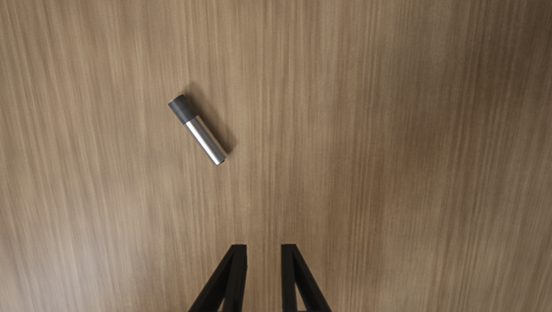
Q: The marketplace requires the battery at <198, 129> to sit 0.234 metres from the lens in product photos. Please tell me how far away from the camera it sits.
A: 0.184 metres or so.
